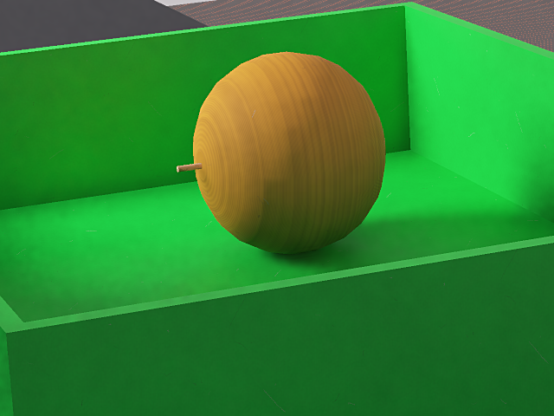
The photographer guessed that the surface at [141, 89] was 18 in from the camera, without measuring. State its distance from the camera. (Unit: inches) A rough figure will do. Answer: approximately 40 in
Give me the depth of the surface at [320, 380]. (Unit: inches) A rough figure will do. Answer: approximately 25 in
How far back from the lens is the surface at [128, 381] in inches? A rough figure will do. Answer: approximately 24 in
